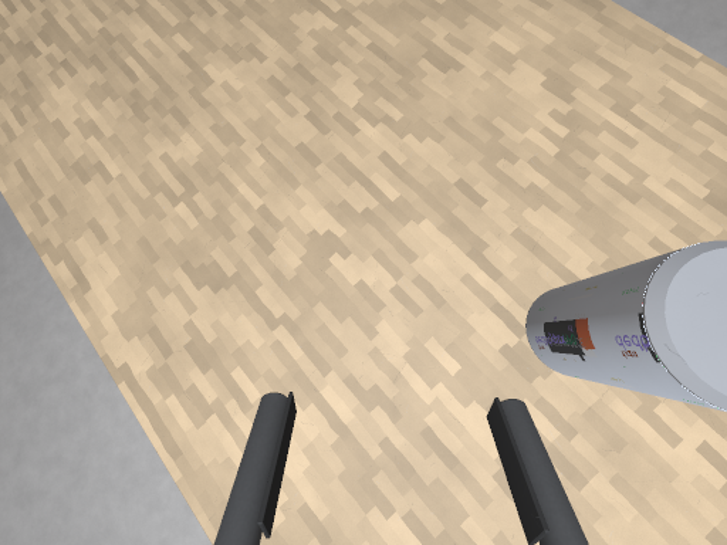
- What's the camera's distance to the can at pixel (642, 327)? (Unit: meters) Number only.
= 0.119
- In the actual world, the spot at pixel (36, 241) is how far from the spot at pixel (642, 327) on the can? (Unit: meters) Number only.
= 0.475
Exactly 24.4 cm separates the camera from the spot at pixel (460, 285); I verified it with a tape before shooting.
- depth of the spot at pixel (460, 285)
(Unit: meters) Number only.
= 0.244
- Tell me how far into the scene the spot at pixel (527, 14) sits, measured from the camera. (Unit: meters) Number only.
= 0.291
